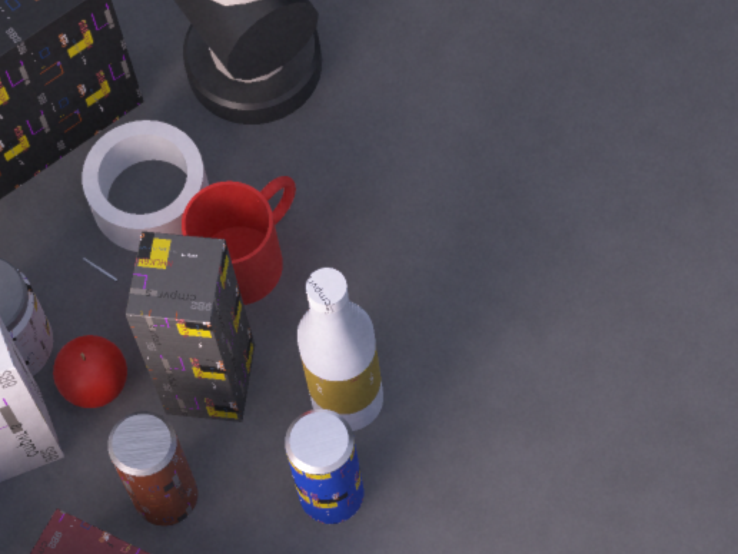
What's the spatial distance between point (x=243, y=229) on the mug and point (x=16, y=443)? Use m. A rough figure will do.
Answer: 0.3 m.
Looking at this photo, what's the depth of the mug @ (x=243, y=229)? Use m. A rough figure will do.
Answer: 1.9 m.
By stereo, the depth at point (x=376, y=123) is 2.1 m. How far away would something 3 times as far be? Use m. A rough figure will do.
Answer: 6.3 m.
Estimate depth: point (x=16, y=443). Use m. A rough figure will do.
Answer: 1.9 m.
